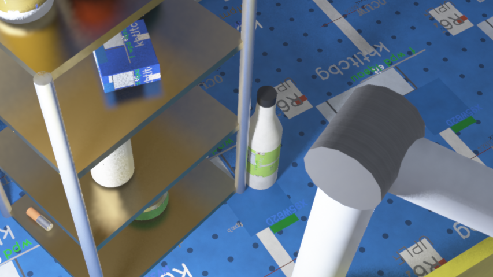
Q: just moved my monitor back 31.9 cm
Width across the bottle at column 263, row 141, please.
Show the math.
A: Depth ≈ 126.9 cm
Edges: (248, 136), (281, 138)
Apparent size = sqrt((281 - 248)^2 + (138 - 136)^2) = 33 px
Focal length ≈ 800 px
Physical size = depth * apparent size / focal length = 126.9 * 33 / 800 = 5.2 cm
